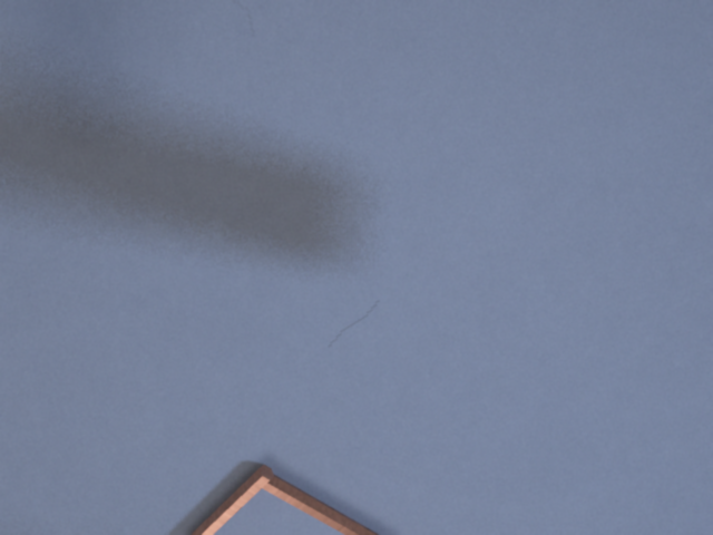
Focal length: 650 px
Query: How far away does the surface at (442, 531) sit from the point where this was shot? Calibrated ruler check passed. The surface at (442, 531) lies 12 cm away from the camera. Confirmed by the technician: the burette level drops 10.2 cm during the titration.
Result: 12 cm.
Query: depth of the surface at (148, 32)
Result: 7.8 cm.
